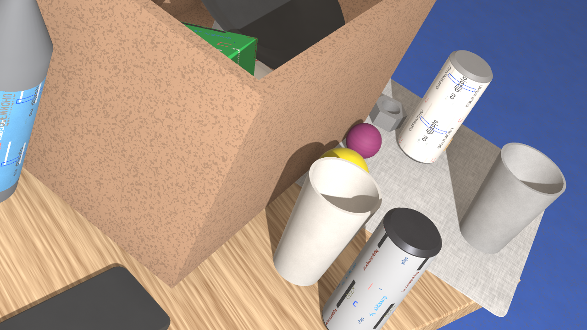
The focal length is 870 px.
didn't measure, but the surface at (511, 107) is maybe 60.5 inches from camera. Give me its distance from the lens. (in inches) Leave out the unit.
100.7
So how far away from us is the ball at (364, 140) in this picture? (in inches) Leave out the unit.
37.2
